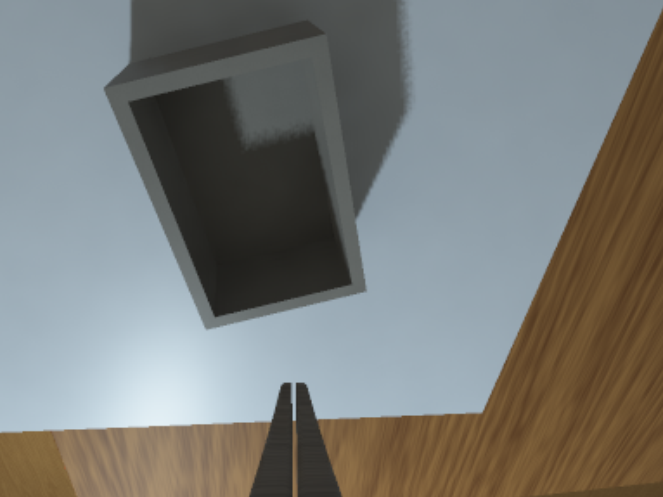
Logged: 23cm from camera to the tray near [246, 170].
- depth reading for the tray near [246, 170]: 23cm
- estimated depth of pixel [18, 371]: 27.4cm
